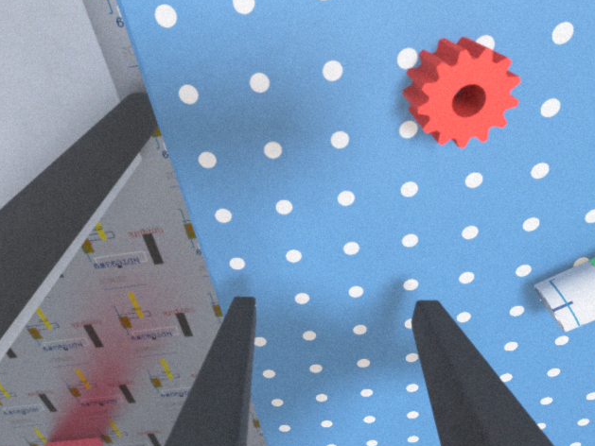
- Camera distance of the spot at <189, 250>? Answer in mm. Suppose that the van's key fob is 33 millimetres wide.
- approx. 1139 millimetres
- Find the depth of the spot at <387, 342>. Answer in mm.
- approx. 176 millimetres
